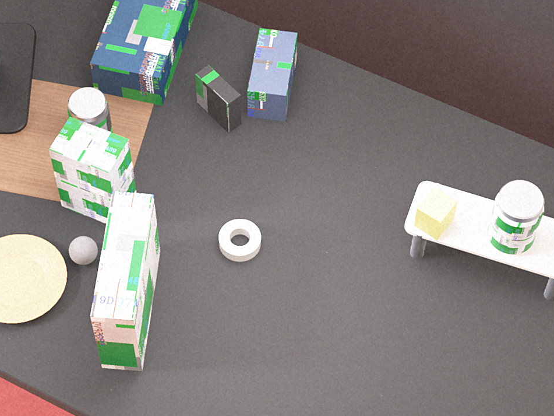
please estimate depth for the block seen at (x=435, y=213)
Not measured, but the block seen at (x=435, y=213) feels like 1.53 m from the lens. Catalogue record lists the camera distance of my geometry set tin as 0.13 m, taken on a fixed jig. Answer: about 1.99 m
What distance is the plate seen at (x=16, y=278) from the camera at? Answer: about 2.06 m
